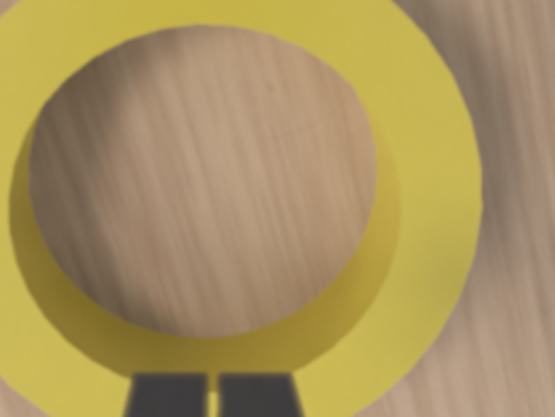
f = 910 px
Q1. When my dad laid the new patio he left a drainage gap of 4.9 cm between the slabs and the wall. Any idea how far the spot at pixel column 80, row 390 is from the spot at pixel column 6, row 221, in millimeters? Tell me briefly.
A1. Looks like 39 millimetres.

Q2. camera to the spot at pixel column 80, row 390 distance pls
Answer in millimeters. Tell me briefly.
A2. The depth is 185 millimetres.

